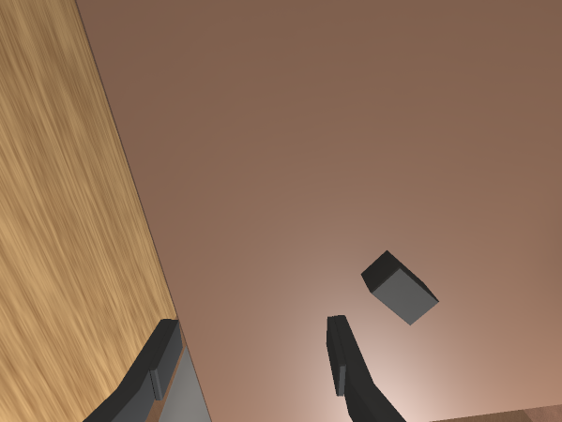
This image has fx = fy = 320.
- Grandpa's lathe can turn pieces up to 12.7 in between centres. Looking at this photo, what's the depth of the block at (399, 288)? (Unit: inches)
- 8.9 in
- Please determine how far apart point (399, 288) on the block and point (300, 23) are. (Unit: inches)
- 7.4 in
